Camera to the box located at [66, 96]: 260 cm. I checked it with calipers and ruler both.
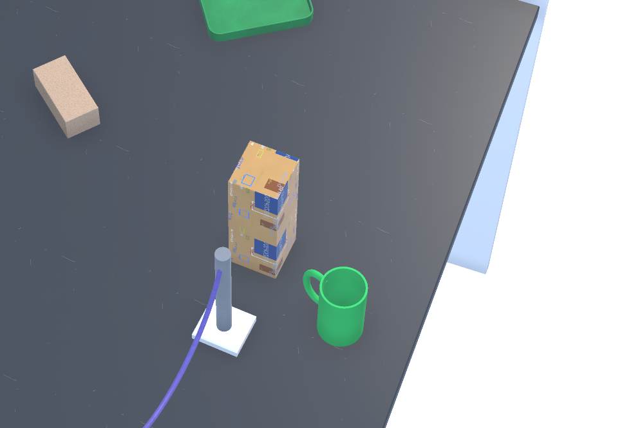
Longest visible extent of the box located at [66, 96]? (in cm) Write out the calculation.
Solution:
Distance from the camera ≈ 260.0 cm (as stated)
Endpoints: (46, 63), (87, 129)
Apparent span = √((87 - 46)² + (129 - 63)²) = 78 px
Focal length ≈ 1830 px
Actual span = distance from the camera × apparent span / focal length = 260.0 × 78 / 1830 = 11.1 cm
